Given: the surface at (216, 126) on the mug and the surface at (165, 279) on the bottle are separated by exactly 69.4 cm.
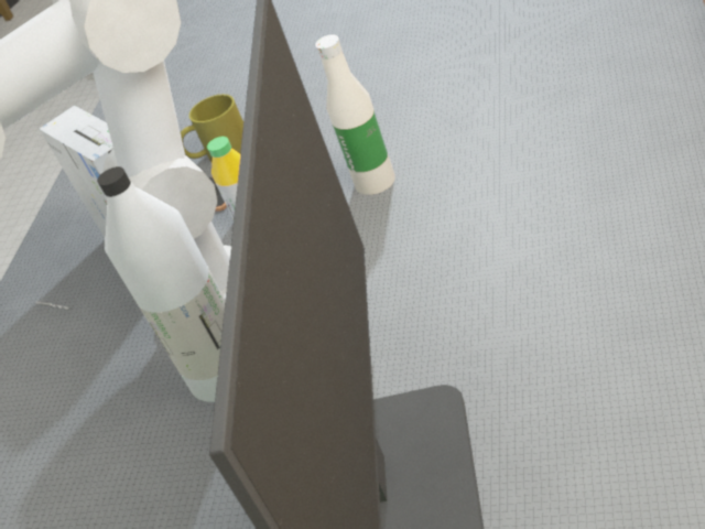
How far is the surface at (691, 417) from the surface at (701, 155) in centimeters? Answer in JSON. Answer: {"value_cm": 55.7}
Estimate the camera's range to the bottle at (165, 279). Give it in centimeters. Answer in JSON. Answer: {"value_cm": 136.4}
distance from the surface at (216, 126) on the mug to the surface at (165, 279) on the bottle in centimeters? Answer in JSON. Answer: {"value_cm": 69.4}
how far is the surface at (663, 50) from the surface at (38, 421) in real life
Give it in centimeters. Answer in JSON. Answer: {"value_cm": 137}
